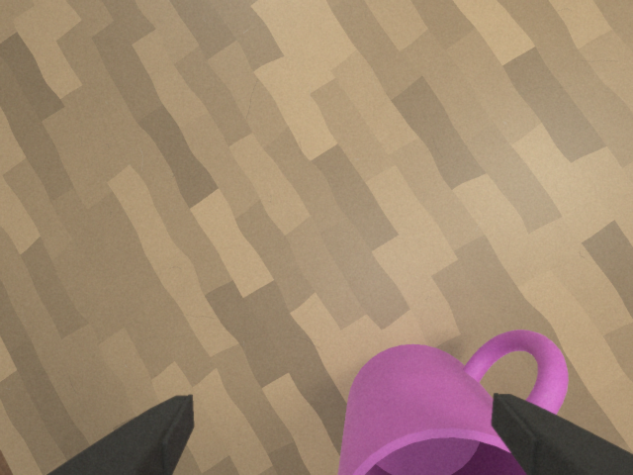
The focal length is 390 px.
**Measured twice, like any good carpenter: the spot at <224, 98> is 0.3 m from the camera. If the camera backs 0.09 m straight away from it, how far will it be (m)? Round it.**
That would be 0.39 m.

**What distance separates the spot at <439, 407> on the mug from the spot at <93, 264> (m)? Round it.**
It comes to 0.28 m.

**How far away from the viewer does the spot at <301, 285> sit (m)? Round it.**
Depth: 0.29 m.

